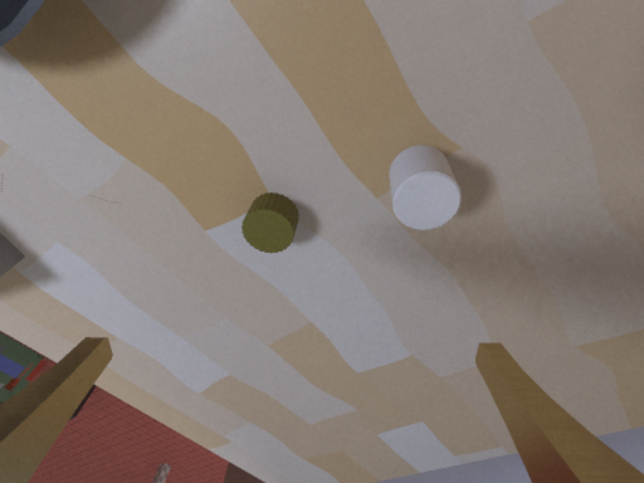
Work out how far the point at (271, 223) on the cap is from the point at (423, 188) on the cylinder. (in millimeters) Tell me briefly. Around 71 mm, point to point.
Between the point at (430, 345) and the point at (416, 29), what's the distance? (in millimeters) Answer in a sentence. The distance is about 180 mm.
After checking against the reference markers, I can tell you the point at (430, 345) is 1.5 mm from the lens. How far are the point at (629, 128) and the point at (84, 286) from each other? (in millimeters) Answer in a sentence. It's about 300 mm.
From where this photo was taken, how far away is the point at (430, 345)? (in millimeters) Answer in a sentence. I think there's been a mix-up: it looks like 233 mm, not 1.5 mm.
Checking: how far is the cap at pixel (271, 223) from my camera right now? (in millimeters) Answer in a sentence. I'd say 169 mm.
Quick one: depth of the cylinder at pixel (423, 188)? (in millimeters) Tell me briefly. Somewhere near 137 mm.
